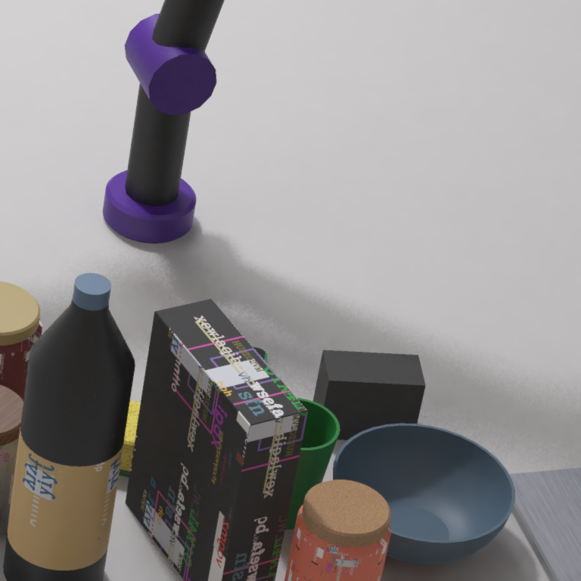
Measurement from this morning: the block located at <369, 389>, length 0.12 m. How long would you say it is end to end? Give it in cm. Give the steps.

Physical size ≈ 12.0 cm (given)
So the length is 12.0 cm.
